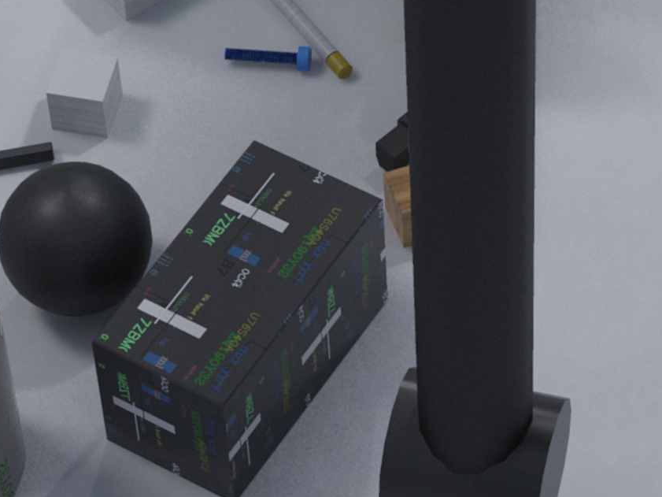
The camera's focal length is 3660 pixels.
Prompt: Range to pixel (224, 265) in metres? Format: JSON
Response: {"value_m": 1.52}

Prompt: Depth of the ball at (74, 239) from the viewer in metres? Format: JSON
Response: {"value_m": 1.54}

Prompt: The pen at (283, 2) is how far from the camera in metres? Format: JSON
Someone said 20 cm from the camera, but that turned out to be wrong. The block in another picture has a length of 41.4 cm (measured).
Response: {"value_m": 1.69}

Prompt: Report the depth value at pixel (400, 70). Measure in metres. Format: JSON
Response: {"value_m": 1.67}

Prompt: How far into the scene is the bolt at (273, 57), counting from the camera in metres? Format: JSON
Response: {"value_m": 1.67}

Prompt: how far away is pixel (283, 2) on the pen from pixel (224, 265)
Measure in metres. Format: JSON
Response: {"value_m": 0.21}

